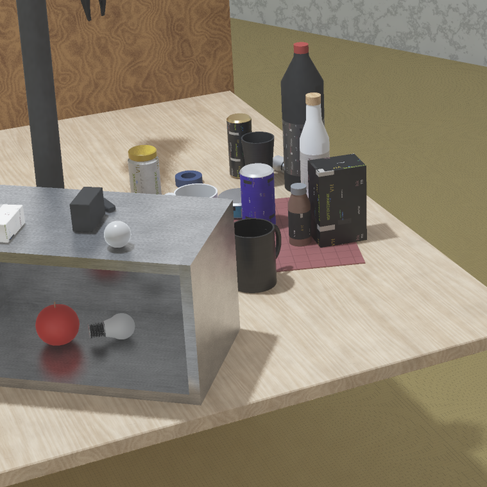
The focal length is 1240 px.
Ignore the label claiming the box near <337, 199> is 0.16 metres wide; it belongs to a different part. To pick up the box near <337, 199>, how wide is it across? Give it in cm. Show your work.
Depth ≈ 235.6 cm
Edge pixels: (310, 202), (366, 198)
Span in pixels = √((366 − 310)² + (202 − 198)²) = 56 px
Actual span = depth × span in pixels / focal length = 235.6 × 56 / 1240 = 10.6 cm
